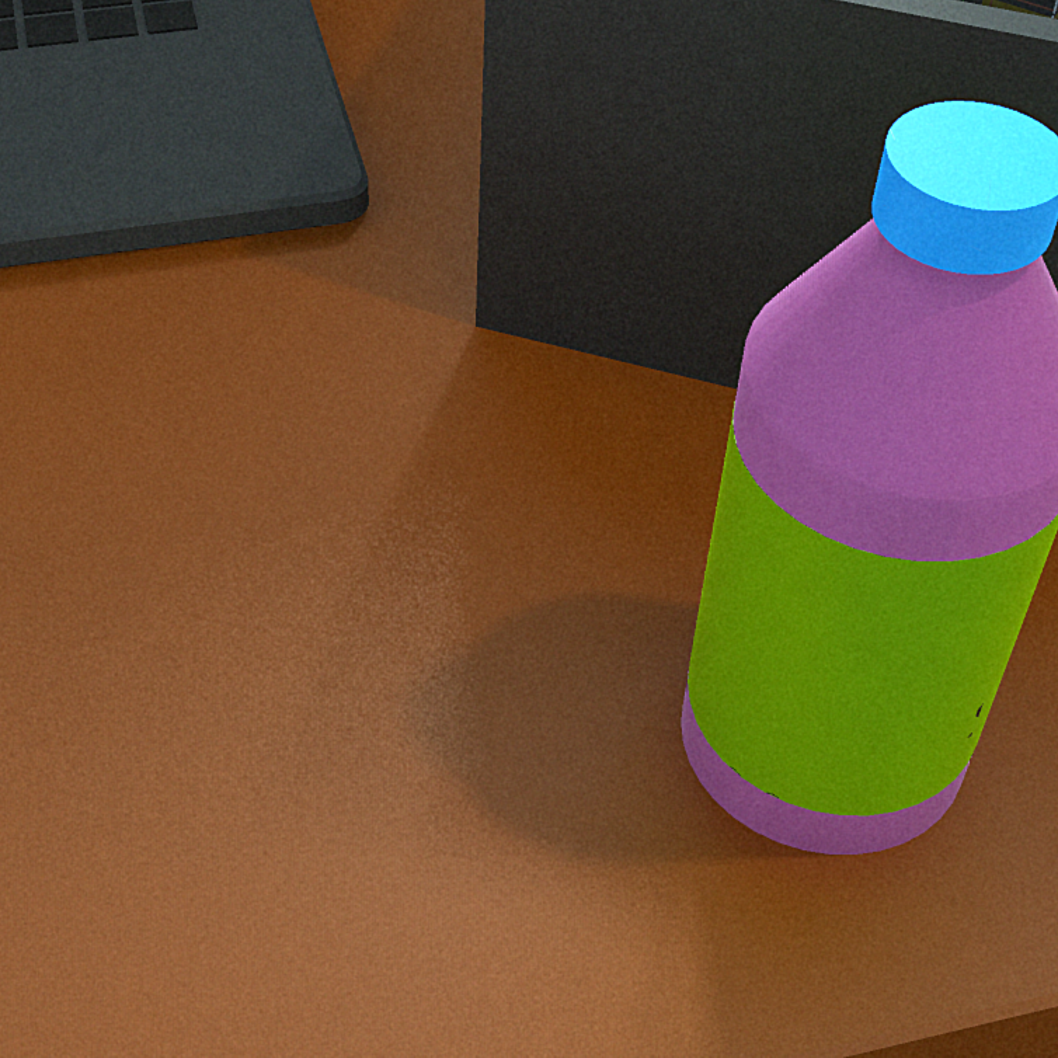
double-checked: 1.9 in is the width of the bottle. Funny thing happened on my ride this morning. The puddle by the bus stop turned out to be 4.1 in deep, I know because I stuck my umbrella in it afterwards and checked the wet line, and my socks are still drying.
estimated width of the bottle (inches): 1.9
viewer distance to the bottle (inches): 9.6
